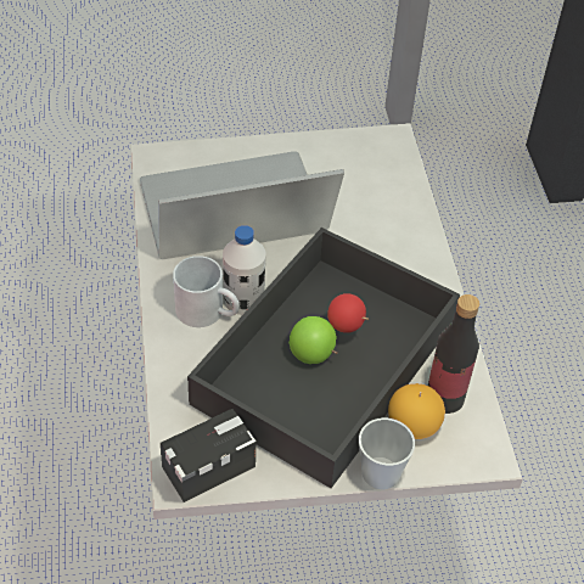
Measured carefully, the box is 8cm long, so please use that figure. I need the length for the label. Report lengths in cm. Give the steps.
Physical size = 8.0 cm (as stated)
No estimate is needed, so the answer is 8.0 cm.
